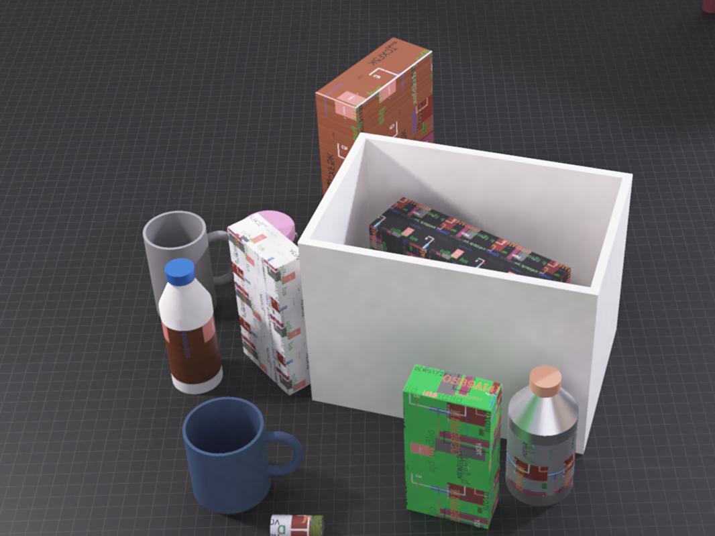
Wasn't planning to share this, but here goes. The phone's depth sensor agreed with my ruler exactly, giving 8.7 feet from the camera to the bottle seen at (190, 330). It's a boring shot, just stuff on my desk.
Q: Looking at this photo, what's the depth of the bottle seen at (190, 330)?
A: 8.7 feet
